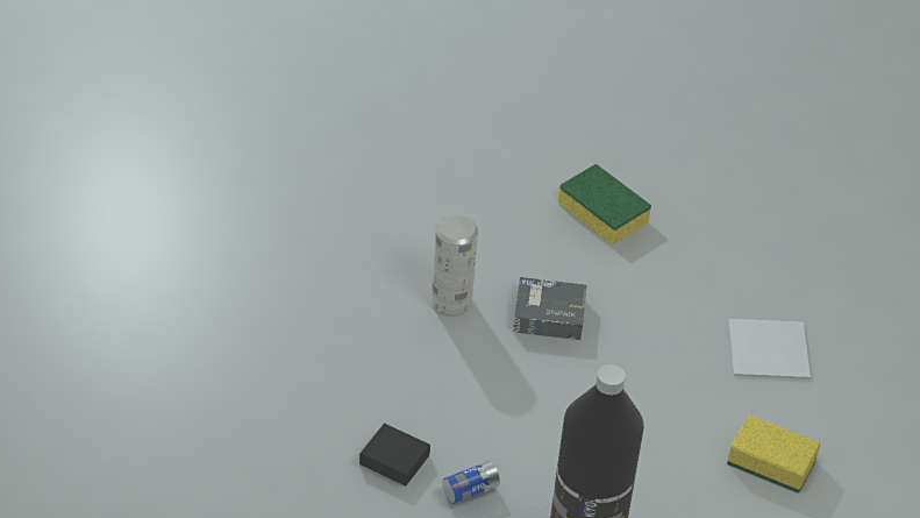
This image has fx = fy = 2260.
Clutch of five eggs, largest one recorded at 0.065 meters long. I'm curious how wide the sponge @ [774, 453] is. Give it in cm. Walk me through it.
Depth ≈ 272.2 cm
Opposite edges: (763, 479), (783, 428)
Apparent span = √((783 - 763)² + (479 - 428)²) = 55 px
Real span = depth × apparent span / focal length = 272.2 × 55 / 2260 = 6.6 cm
